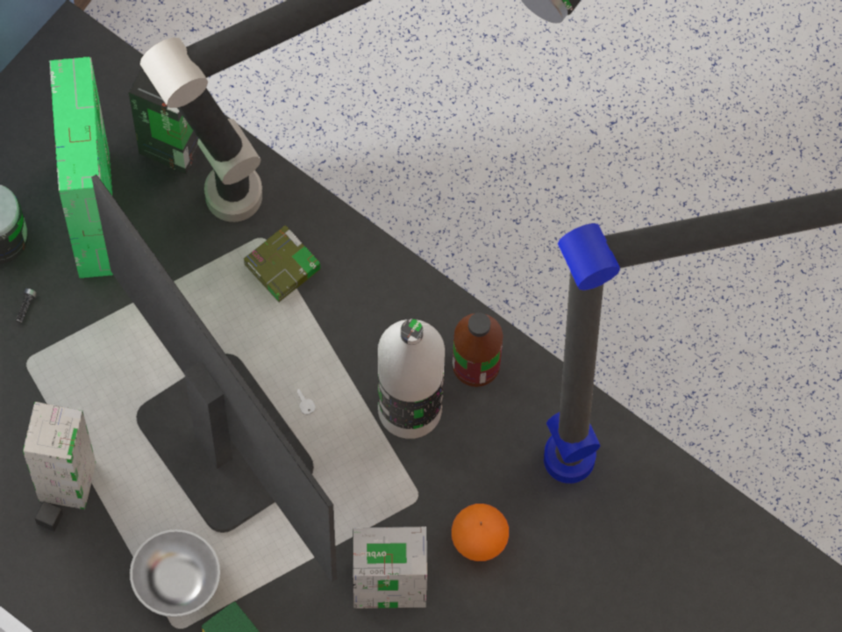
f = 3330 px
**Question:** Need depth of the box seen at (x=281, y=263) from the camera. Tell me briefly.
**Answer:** Close to 4.65 m.

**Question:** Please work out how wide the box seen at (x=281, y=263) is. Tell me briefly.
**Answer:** Something like 0.08 m.

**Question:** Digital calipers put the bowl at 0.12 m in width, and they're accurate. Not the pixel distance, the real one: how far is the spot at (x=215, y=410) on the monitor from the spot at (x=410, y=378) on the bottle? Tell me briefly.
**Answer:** 0.26 m

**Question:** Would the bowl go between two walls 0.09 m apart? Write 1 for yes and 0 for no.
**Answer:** 0

